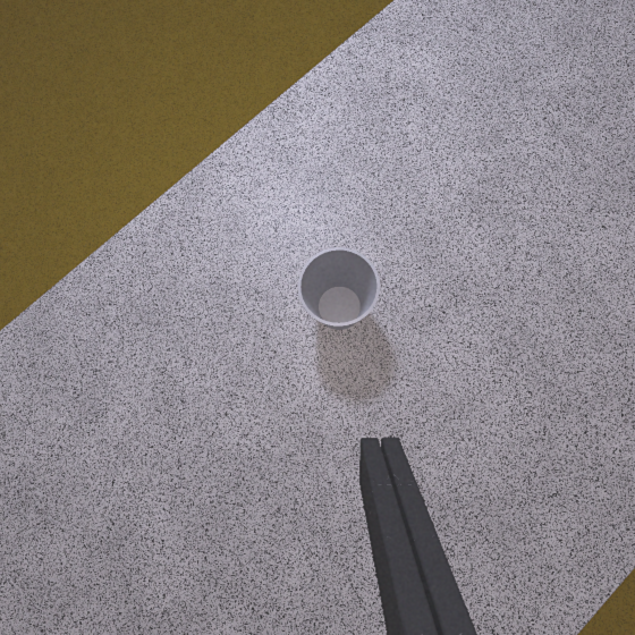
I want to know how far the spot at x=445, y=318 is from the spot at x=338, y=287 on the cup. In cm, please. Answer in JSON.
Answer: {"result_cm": 13}
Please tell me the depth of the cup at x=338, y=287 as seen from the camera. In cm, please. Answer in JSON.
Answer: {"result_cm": 42.6}
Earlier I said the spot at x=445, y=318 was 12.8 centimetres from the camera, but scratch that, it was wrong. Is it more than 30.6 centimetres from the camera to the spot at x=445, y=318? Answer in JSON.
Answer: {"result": true}
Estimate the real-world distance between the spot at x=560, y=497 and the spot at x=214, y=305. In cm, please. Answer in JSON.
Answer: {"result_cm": 43.6}
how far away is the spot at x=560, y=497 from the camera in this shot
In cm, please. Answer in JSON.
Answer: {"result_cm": 36.5}
